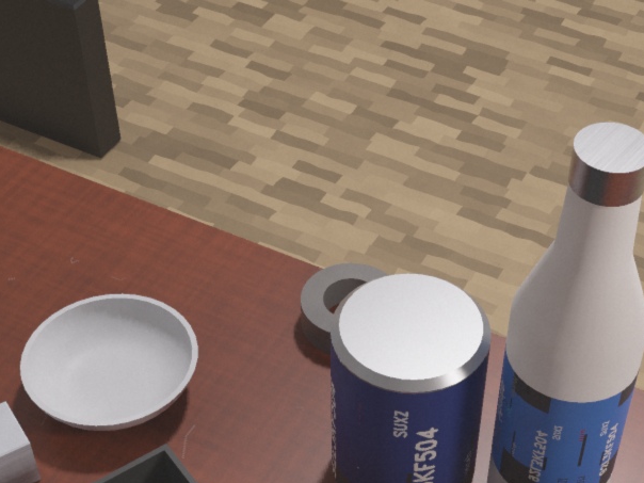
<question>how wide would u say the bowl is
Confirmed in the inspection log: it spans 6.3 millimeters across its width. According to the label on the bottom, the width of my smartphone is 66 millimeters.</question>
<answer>That 6.3 millimeters doesn't fit this picture. I'd estimate 92 millimeters.</answer>
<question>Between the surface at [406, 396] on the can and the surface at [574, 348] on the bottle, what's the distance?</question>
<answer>My estimate is 80 millimeters.</answer>
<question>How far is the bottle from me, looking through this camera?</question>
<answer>I'd say 524 millimeters.</answer>
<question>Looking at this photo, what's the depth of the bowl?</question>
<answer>About 700 millimeters.</answer>
